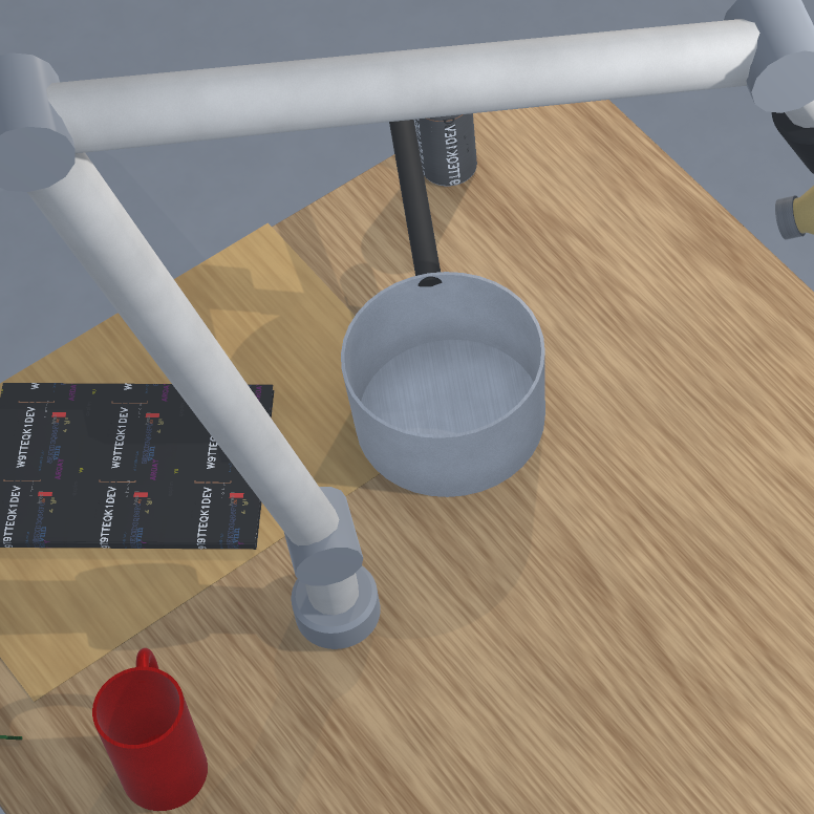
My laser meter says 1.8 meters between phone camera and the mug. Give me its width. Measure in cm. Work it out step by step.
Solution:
Depth ~ 180.0 cm (your figure)
Edges: (107, 752), (189, 714)
Size in the image = sqrt((189 - 107)**2 + (752 - 714)**2) = 90 px
Focal length ~ 2200 px
True size = depth * size in the image / focal length = 180.0 * 90 / 2200 = 7.4 cm
